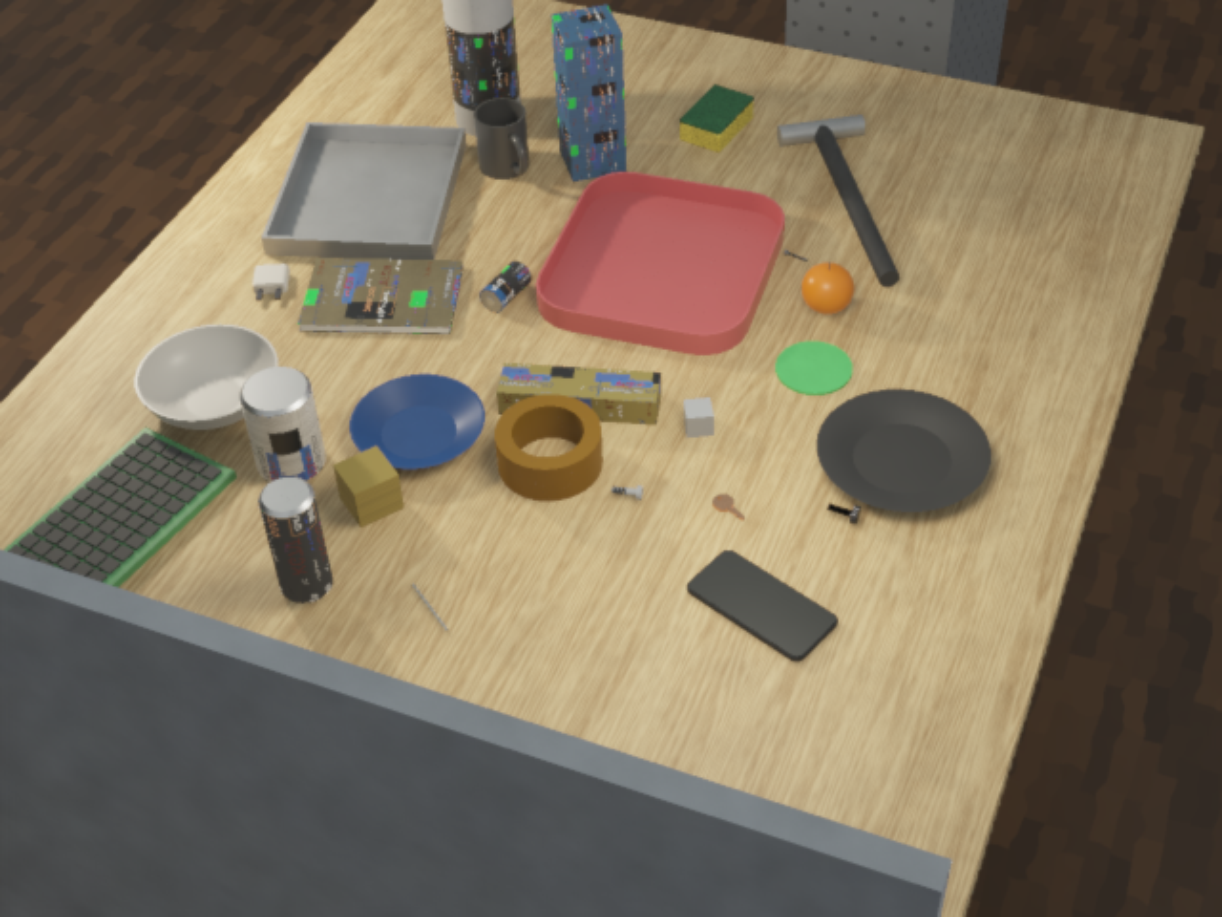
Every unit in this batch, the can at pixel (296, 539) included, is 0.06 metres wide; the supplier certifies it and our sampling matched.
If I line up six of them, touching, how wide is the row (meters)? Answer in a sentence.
Going by the figure you gave, it's 0.36 metres.
